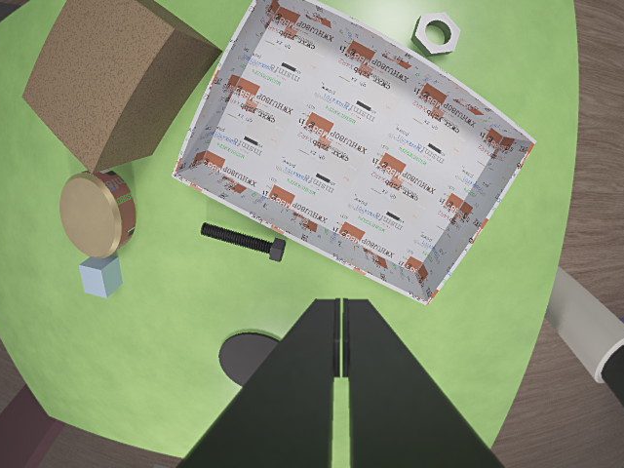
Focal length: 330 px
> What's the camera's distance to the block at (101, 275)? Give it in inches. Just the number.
11.1
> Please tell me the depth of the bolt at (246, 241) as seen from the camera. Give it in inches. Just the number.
10.8
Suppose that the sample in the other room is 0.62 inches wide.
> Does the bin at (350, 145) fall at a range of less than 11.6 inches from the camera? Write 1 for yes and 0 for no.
1
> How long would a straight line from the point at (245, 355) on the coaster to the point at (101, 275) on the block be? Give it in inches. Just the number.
6.8
